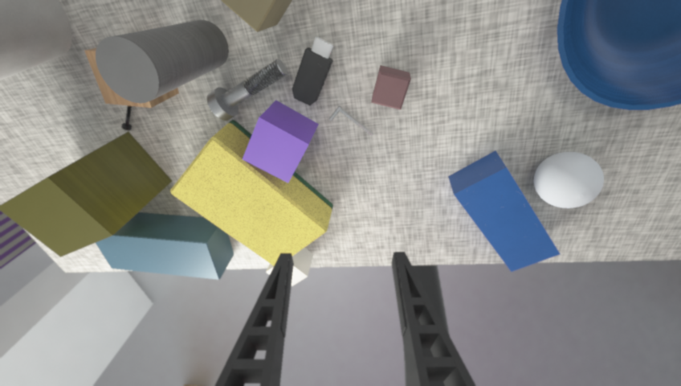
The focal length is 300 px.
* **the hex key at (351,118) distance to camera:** 23cm.
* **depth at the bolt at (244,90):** 21.3cm.
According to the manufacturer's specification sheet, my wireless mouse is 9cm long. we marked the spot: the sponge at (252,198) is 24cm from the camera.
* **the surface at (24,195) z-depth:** 21.3cm.
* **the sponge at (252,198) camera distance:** 24cm.
